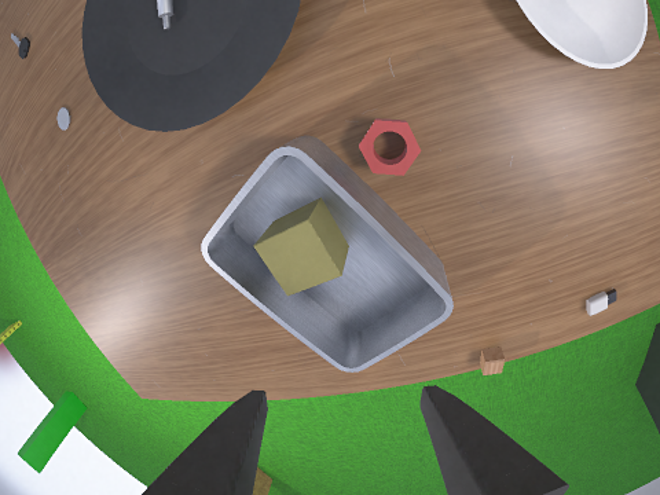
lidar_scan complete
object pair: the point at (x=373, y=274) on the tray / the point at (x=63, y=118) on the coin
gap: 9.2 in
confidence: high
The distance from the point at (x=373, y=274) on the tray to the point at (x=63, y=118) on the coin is 9.2 in.
